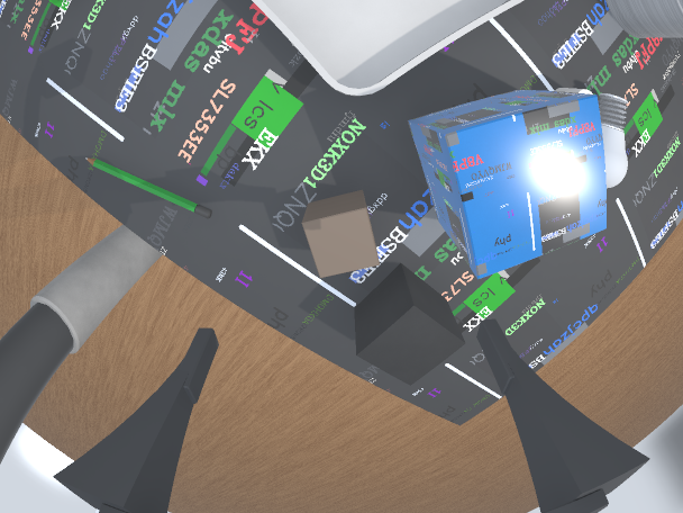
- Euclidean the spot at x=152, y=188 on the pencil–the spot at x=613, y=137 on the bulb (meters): 0.357
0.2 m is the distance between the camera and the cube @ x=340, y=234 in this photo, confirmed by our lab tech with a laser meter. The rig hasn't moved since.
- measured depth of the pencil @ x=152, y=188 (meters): 0.219
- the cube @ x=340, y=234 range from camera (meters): 0.2
